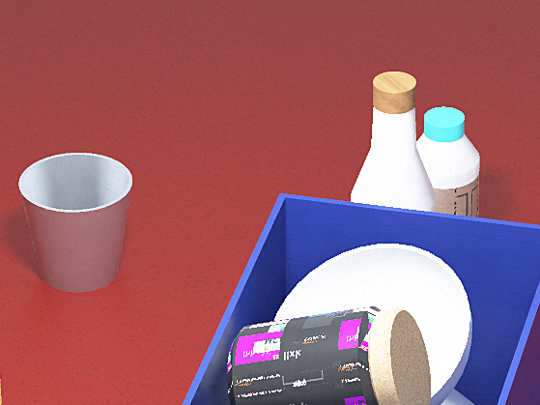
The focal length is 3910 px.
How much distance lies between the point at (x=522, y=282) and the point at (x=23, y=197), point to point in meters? Around 0.4m.
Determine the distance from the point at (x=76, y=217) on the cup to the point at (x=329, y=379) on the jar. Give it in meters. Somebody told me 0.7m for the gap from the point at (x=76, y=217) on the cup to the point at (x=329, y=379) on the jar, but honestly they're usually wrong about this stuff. Around 0.4m.
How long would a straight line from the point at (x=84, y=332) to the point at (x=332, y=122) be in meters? Around 0.4m.
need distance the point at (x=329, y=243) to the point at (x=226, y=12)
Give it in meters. Around 0.6m.
